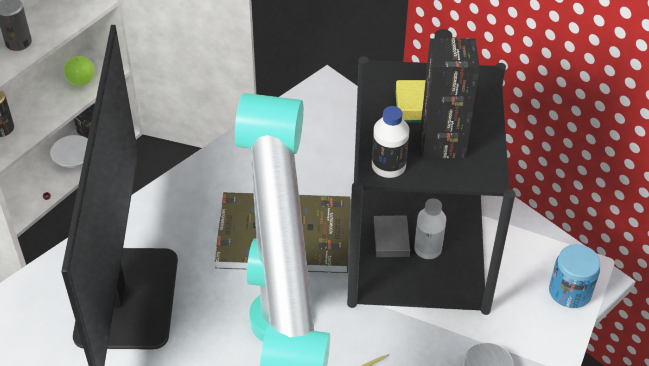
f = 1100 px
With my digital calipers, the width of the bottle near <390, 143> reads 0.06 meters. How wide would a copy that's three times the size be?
0.18 meters
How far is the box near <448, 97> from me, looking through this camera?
1.87 meters
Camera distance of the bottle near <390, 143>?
1.89 meters
